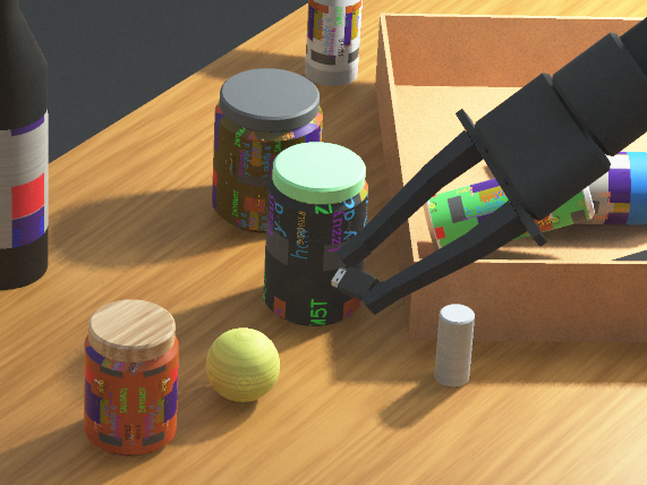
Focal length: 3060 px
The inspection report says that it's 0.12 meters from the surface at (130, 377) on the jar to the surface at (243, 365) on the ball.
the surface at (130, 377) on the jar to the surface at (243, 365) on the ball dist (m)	0.12
